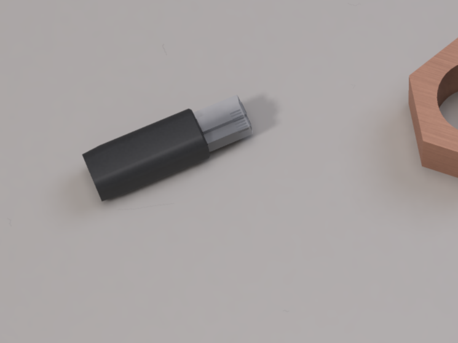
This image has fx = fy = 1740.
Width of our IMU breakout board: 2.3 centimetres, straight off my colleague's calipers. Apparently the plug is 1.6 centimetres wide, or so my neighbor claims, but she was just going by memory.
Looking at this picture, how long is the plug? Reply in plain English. The span of the plug along its longest direction is 5.1 centimetres.
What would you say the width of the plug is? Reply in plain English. The plug measures 1.7 centimetres across.
